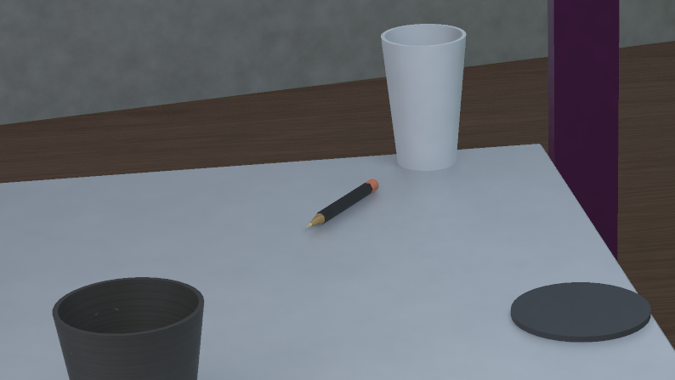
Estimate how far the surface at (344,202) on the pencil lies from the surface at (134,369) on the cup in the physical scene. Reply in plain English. Straight-line distance, the surface at (134,369) on the cup to the surface at (344,202) on the pencil: 43.9cm.
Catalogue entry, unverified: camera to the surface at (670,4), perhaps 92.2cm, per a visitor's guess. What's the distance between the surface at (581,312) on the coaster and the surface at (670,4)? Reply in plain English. The straight-line distance between the surface at (581,312) on the coaster and the surface at (670,4) is 335.8cm.
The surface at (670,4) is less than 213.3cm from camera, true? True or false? False
